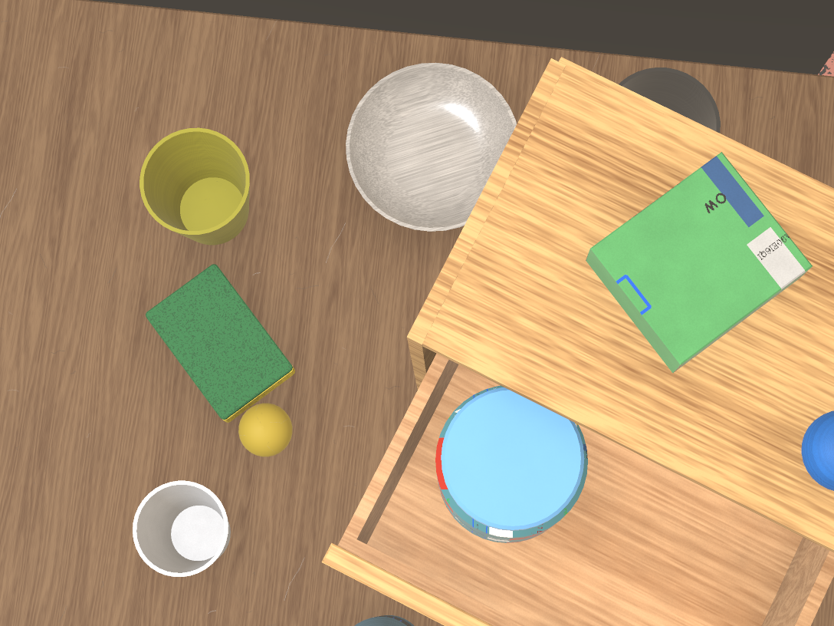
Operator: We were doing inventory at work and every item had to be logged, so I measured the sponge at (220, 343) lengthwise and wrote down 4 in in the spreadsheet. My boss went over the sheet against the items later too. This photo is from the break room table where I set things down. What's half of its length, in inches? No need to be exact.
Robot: 2 in
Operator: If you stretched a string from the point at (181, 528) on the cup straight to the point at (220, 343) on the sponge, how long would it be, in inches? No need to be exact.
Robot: approx. 5 in
